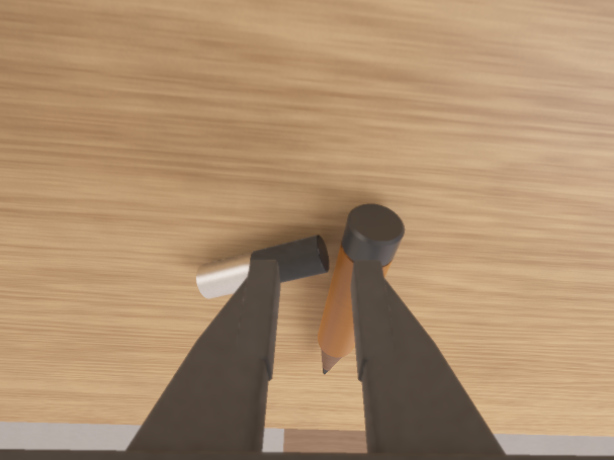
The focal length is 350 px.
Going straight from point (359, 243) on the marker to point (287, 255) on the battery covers 3 cm.
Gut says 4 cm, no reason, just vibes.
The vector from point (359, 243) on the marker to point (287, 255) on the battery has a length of 3 cm.
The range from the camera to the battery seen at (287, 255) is 12 cm.
